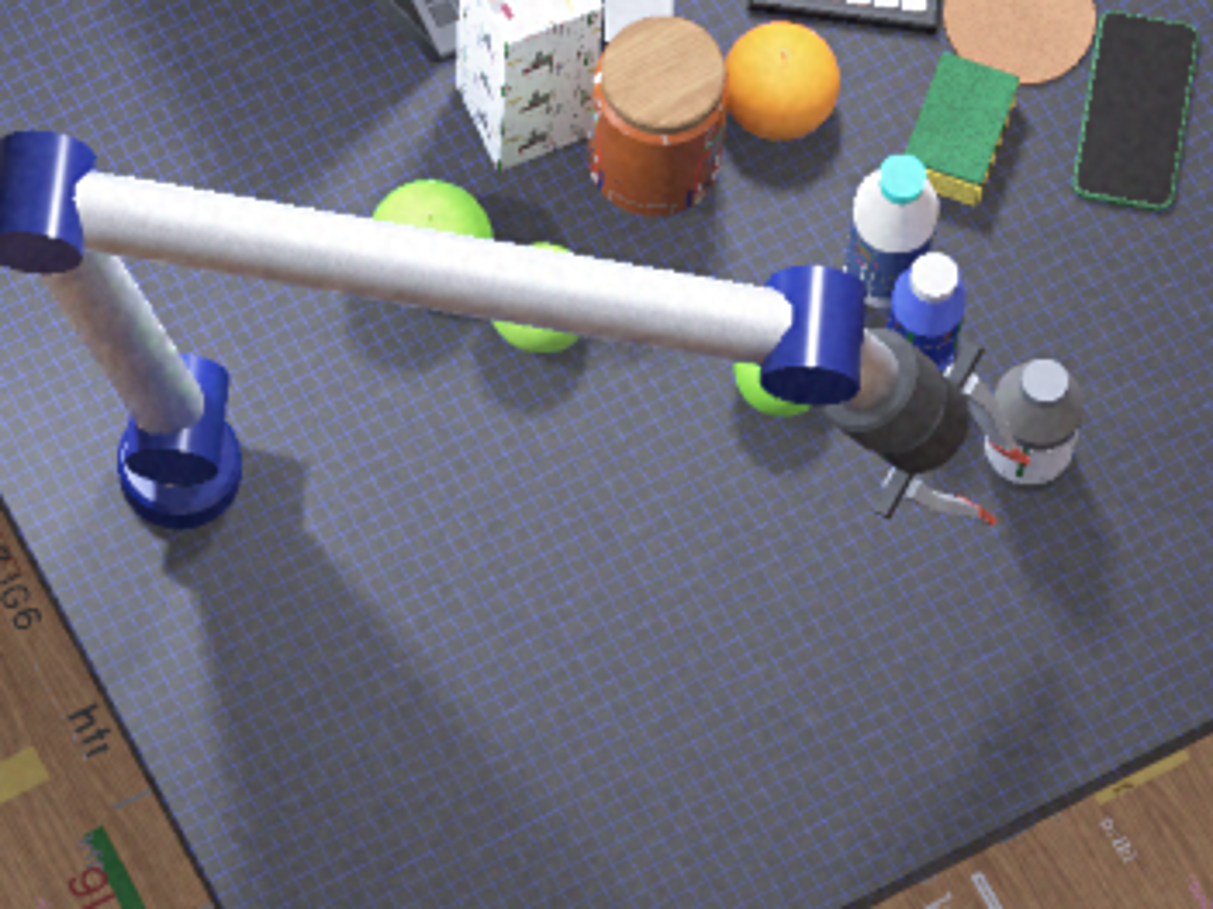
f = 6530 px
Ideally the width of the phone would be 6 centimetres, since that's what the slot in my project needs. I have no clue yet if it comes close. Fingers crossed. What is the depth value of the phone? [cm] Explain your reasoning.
Actual size: about 6.8 cm
Endpoints: (1086, 103), (1184, 119)
Size in the image = sqrt((1184 - 1086)^2 + (119 - 103)^2) = 99 px
Distance = focal length * actual size / size in the image = 6530 * 6.8 / 99 = 448.5 cm
